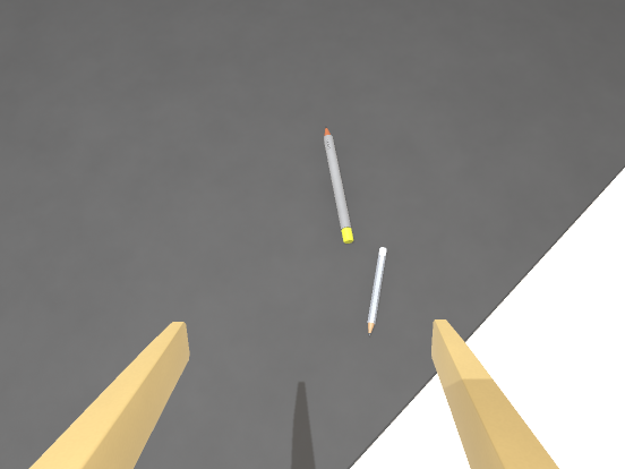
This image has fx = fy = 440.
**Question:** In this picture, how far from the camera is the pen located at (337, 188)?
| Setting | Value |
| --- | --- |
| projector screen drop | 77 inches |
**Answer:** The camera is 17.6 inches from the pen located at (337, 188).

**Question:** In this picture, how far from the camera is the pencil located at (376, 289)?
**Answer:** Looks like 16 inches.

